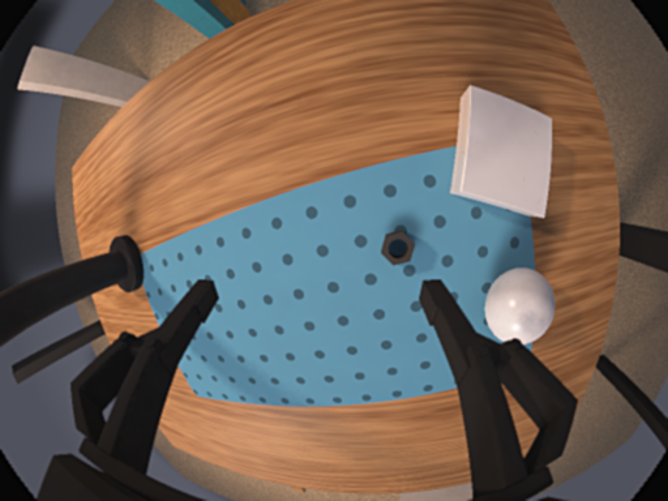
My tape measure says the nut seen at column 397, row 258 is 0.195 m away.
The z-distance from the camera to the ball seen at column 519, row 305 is 0.138 m.
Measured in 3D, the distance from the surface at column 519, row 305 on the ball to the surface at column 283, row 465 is 0.463 m.
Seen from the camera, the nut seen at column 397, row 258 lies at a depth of 0.195 m.
